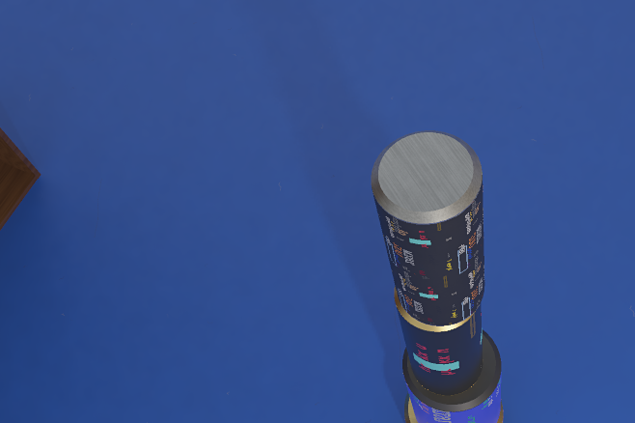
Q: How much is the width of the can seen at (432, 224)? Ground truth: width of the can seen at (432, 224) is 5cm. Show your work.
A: True size = 5.0 cm, as given
No estimate is needed, so the answer is 5.0 cm.
